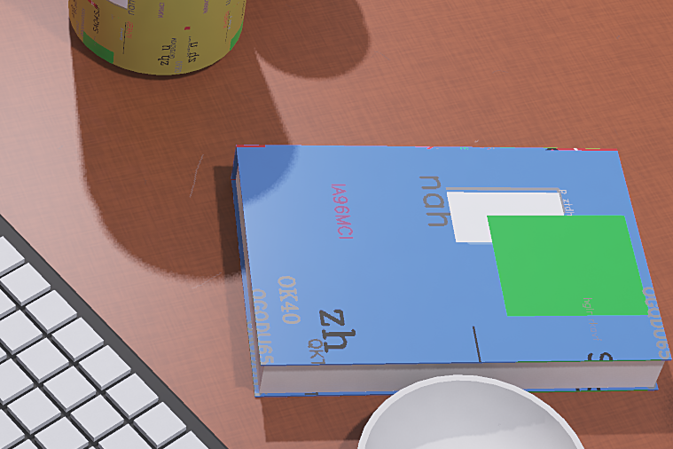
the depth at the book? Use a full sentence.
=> In camera coordinates, the book has a depth of 95cm.
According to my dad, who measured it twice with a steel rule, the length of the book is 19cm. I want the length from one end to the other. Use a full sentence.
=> Along its longest axis, the book measures 19cm.
